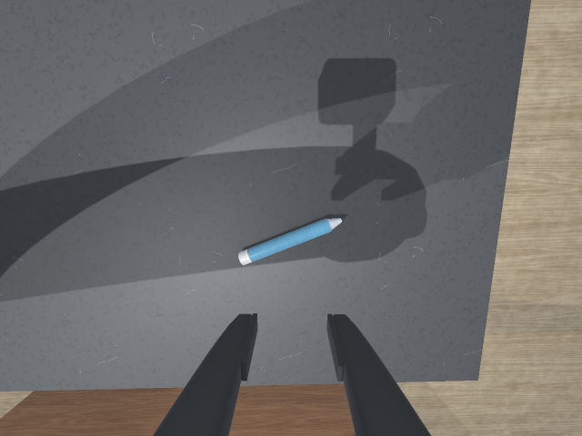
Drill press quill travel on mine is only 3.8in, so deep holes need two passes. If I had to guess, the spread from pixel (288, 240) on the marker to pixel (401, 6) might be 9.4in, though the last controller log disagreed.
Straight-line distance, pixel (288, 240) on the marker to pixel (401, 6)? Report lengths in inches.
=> 9.2in.
